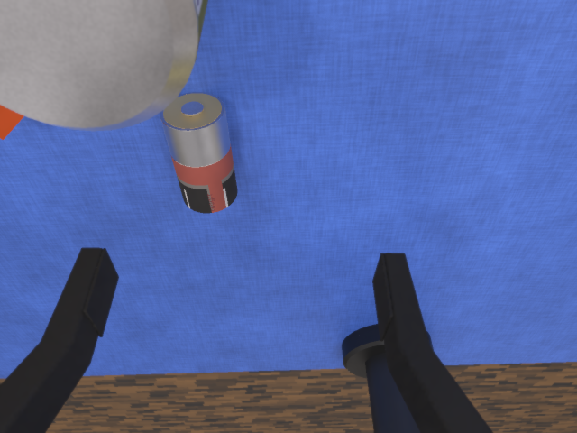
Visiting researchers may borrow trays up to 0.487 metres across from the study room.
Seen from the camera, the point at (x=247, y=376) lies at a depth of 2.451 metres.
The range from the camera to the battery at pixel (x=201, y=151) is 0.239 metres.
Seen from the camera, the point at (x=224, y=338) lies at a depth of 0.463 metres.
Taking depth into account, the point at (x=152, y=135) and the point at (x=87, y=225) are 0.101 metres apart.
